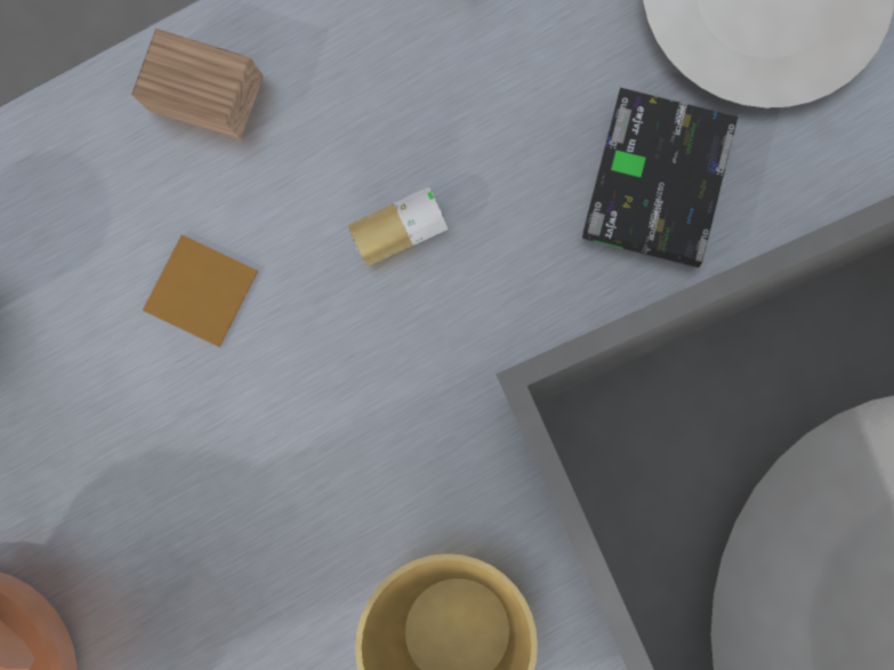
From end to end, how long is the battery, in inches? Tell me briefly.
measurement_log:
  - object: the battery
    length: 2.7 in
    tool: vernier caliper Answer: 2.7 in.
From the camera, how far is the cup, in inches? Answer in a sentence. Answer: That's 45.9 in.
